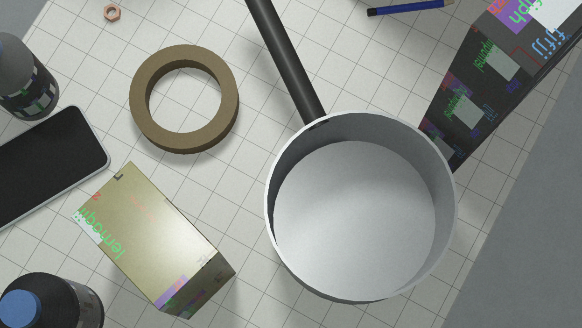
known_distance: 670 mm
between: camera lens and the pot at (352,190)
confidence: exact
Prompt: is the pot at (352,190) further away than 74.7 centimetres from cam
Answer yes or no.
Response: No.

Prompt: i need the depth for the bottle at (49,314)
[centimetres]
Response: 55 centimetres.

